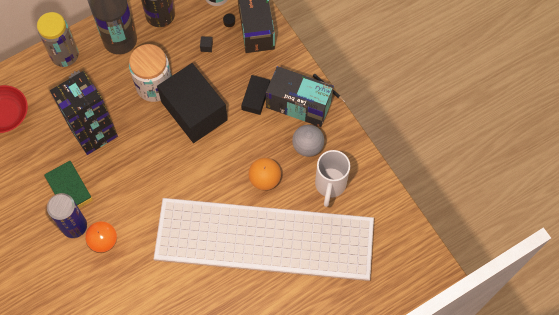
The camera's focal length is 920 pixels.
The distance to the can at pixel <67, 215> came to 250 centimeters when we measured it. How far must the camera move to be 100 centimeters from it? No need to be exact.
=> 150 centimeters
